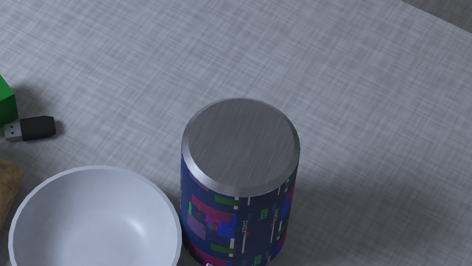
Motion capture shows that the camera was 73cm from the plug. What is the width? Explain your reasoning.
Depth = 73.0 cm (from the question)
Endpoints: (28, 118), (31, 140)
Apparent span = √((31 - 28)² + (140 - 118)²) = 22 px
Focal length ≈ 1260 px
Real span = depth · apparent span / focal length = 73.0 · 22 / 1260 = 1.3 cm
